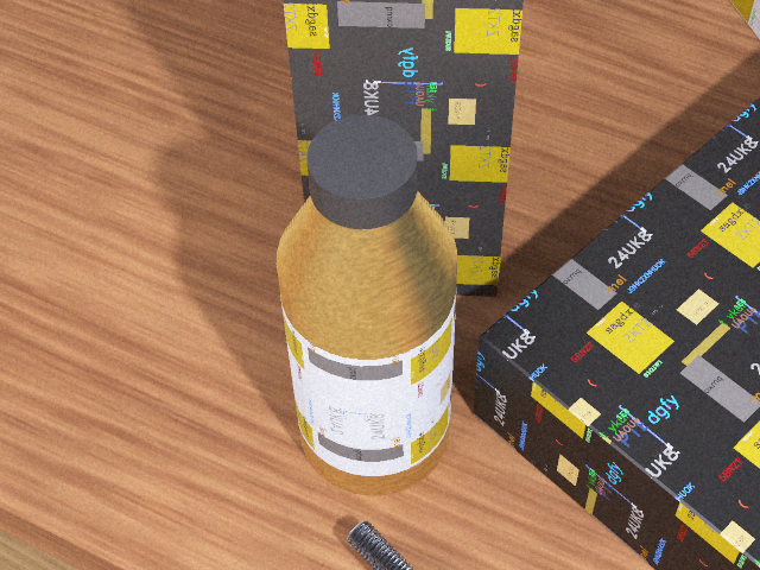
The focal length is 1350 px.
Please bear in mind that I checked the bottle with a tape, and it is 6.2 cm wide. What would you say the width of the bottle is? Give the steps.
Physical size = 6.2 cm (given)
Answer: 6.2 cm
